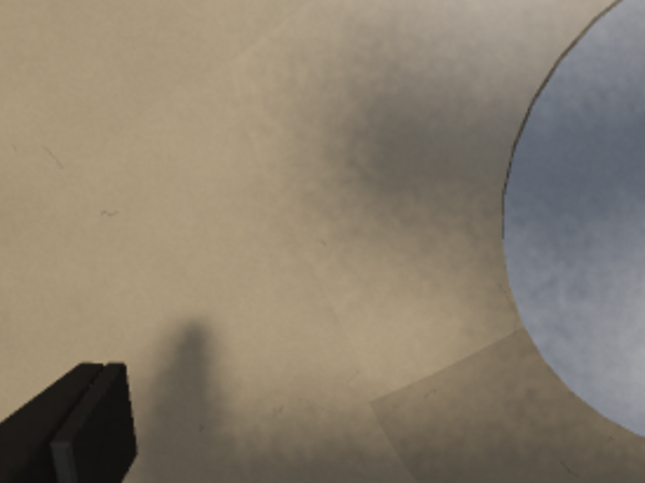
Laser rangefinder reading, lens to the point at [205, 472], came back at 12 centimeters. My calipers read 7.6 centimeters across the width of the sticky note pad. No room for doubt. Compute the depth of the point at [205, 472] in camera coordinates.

12 centimeters

